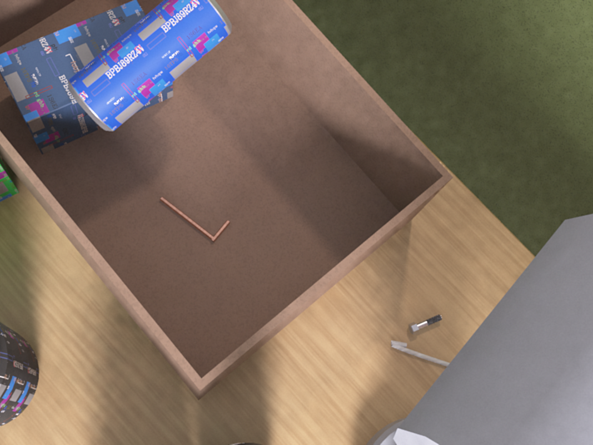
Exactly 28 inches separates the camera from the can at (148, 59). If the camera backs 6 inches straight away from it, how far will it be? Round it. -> 34 inches
